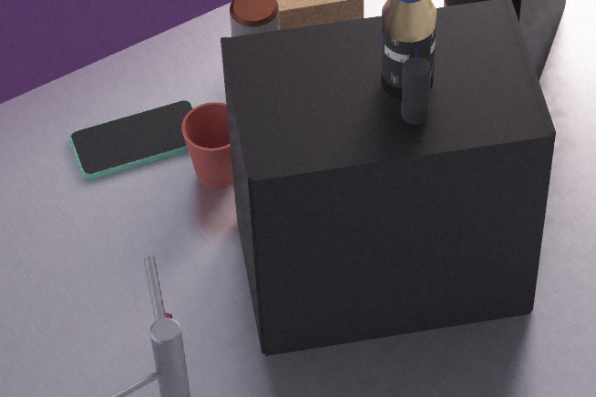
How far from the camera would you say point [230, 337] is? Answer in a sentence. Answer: Its depth is about 6.1 ft.
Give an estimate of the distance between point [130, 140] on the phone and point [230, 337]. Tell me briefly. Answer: Looks like 0.9 ft.
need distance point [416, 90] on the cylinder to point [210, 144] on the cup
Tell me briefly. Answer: Estimated: 1.4 ft.
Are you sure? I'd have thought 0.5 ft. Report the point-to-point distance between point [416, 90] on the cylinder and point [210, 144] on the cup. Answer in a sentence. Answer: The distance is about 1.4 ft.
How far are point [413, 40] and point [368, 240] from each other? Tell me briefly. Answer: Around 0.7 ft, point to point.
